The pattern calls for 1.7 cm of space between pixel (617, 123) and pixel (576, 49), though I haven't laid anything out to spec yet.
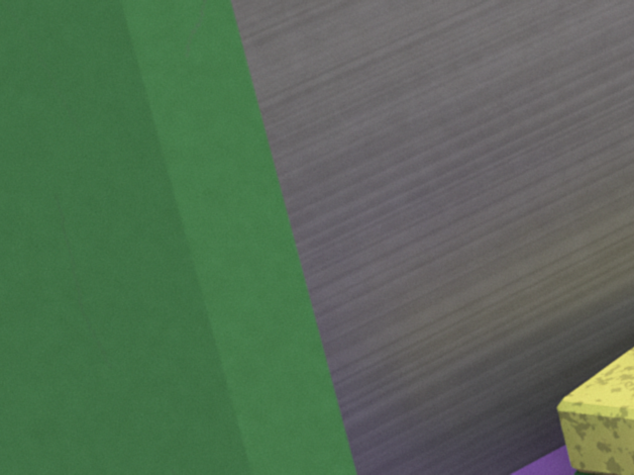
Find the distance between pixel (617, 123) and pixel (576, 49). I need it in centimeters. 2.6 cm.
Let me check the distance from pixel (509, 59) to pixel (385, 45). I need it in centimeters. 4.1 cm.
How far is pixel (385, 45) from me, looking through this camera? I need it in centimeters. 86.4 cm.
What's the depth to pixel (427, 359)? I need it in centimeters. 88.6 cm.
